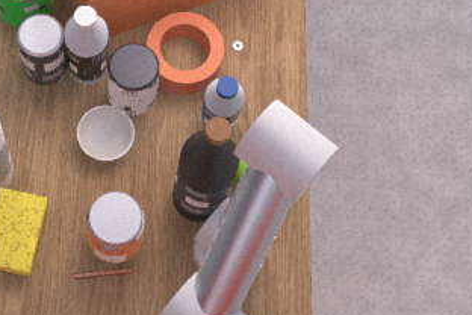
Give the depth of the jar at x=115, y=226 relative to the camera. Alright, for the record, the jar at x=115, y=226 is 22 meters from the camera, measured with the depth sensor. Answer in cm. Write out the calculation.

22 meters can't be right, so I'll go by the picture.
True size ≈ 7.4 cm
Edges: (86, 227), (142, 227)
Size in the image = 142 - 86 = 56 px
Focal length ≈ 1030 px
Distance = focal length * true size / size in the image = 1030 * 7.4 / 56 = 136.1 cm
